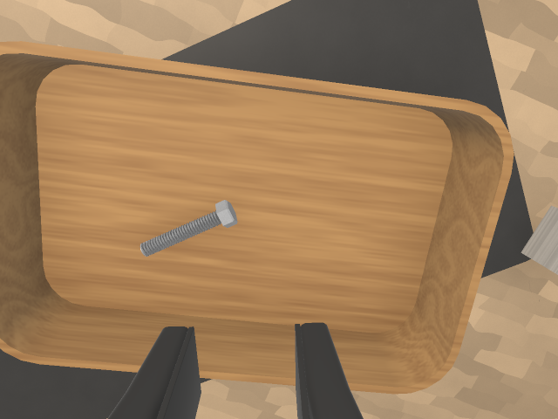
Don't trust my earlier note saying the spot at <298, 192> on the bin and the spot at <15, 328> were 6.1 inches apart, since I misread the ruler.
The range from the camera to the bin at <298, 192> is 10 inches.
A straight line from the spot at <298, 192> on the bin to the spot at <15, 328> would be 7.5 inches long.
